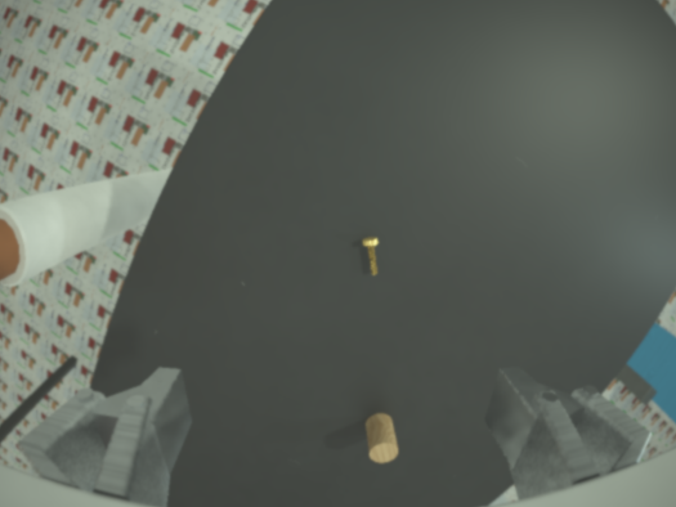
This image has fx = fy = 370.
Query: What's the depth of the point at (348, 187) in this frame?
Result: Somewhere near 295 mm.
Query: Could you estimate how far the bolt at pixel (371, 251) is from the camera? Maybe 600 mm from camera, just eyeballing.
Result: Looks like 302 mm.
